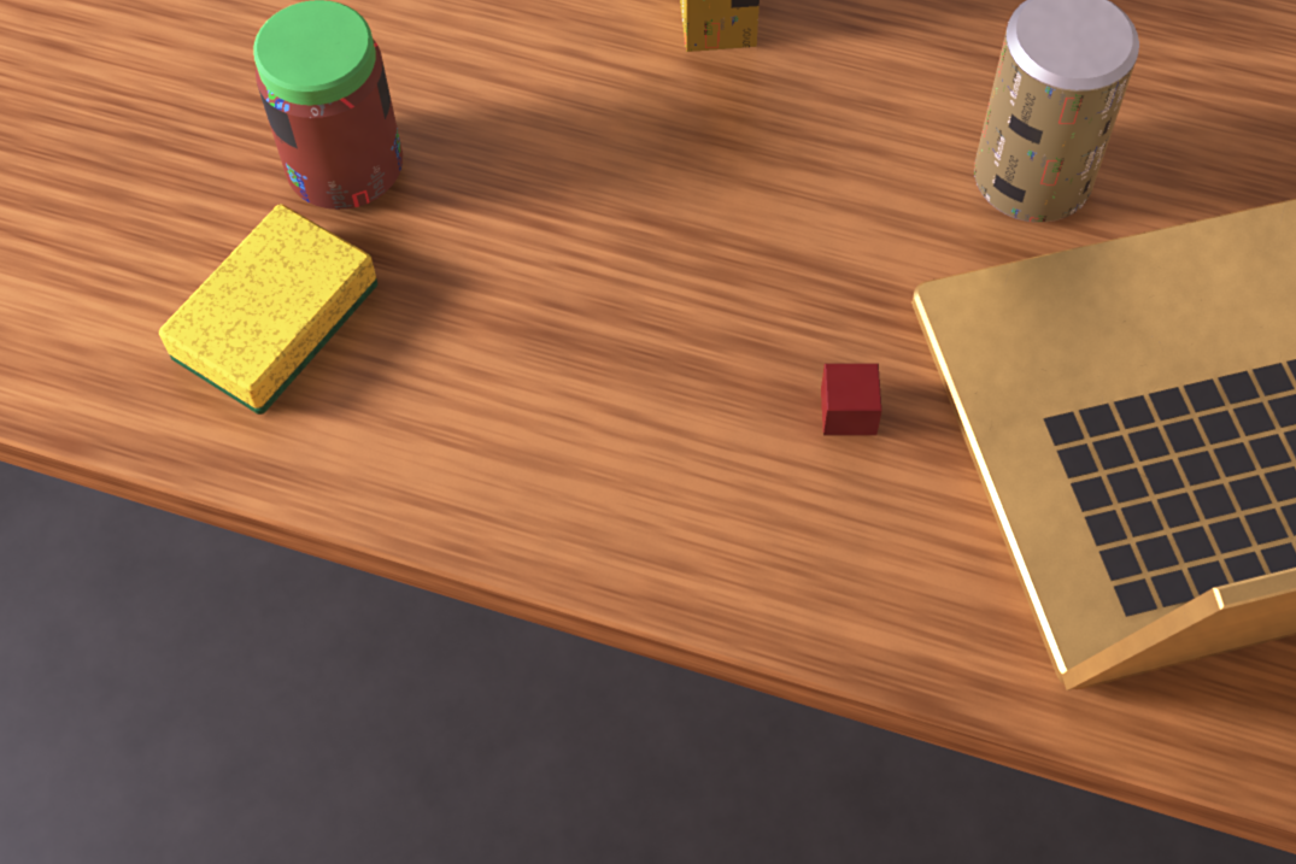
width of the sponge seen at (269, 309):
7 cm
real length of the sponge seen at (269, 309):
10 cm
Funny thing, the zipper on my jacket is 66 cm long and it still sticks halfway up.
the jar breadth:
6 cm
